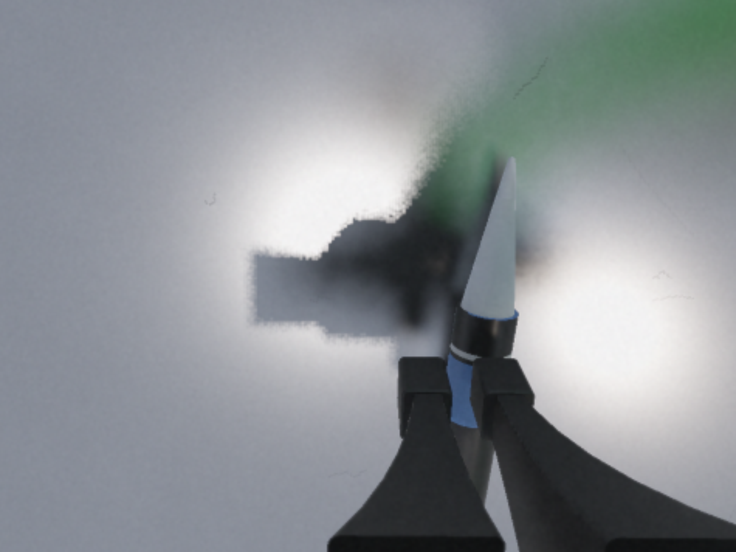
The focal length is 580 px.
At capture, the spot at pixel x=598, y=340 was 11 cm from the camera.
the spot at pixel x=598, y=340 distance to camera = 11 cm
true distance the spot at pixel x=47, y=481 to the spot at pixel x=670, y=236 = 13.3 cm
